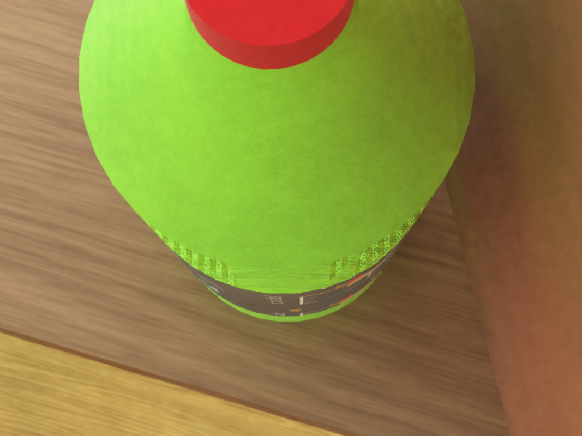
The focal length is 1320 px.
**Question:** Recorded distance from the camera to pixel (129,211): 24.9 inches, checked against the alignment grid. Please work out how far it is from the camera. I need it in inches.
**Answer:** 24.9 inches.

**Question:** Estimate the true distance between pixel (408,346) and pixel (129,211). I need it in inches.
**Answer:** 5.8 inches.

